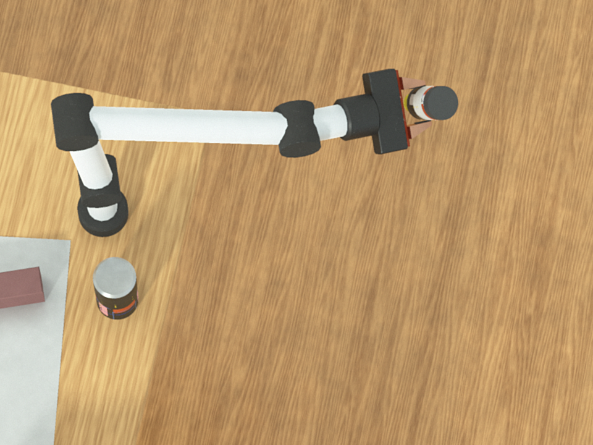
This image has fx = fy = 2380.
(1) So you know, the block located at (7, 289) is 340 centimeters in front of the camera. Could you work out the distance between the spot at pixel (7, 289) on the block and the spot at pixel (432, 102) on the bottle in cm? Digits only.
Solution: 67
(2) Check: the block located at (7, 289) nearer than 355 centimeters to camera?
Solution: Yes.
